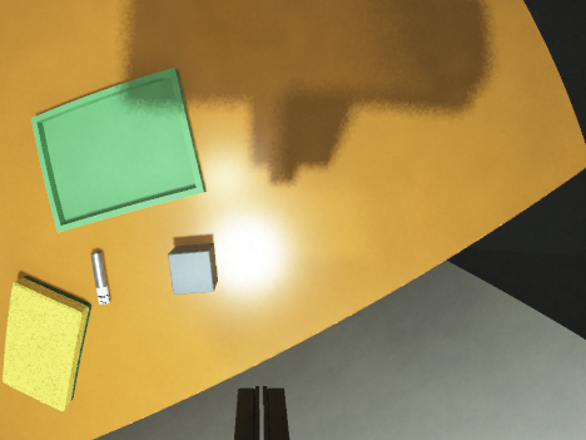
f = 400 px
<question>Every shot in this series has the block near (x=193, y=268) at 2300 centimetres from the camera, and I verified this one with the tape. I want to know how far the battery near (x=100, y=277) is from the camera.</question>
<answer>~29.8 centimetres</answer>
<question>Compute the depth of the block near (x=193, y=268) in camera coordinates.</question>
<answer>Roughly 28.3 centimetres. The 2300 centimetres figure must have the wrong number or unit.</answer>
